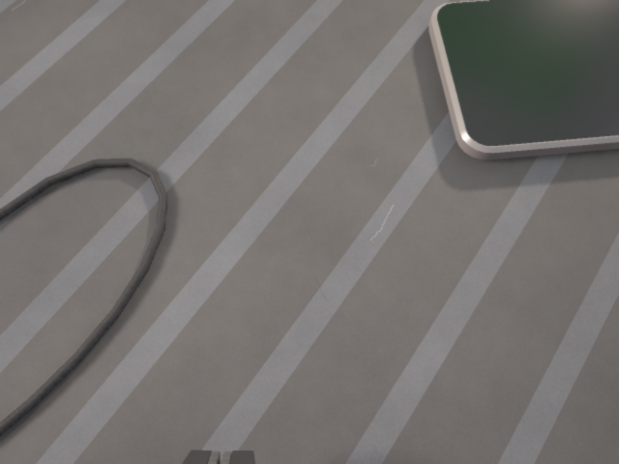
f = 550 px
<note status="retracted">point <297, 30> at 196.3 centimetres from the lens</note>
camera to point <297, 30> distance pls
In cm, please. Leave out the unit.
23

